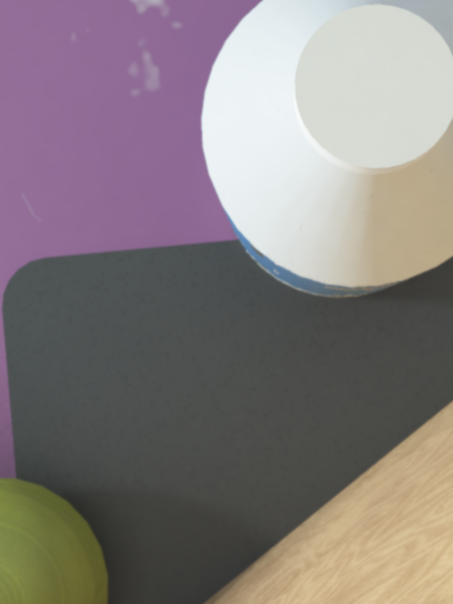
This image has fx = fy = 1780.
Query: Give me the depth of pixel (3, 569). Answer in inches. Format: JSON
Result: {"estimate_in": 18.5}
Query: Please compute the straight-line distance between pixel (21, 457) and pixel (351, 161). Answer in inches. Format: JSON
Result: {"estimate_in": 9.1}
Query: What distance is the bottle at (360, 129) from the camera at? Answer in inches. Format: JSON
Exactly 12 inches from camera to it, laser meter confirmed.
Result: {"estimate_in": 12}
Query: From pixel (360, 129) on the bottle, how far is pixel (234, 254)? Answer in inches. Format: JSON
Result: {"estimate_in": 7.6}
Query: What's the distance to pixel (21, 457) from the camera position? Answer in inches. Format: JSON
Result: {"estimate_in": 19.6}
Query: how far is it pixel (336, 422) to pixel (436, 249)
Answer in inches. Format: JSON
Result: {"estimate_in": 5.7}
